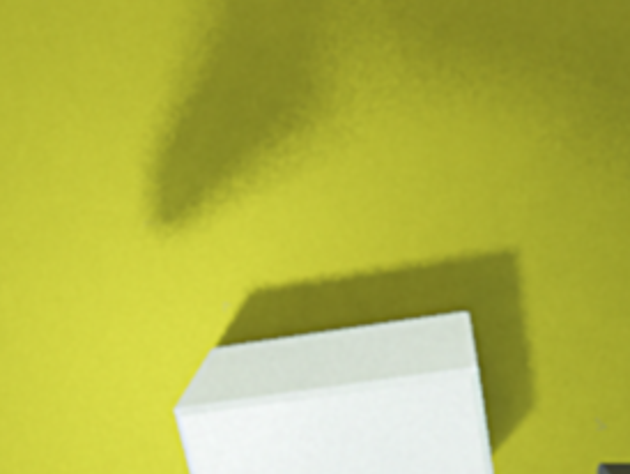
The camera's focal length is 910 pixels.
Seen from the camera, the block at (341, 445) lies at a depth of 16.4 centimeters.
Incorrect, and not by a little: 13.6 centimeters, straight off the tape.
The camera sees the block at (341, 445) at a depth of 13.6 centimeters.
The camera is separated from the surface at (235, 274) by 16.1 centimeters.
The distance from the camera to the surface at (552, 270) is 15.5 centimeters.
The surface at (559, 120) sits 14.9 centimeters from the camera.
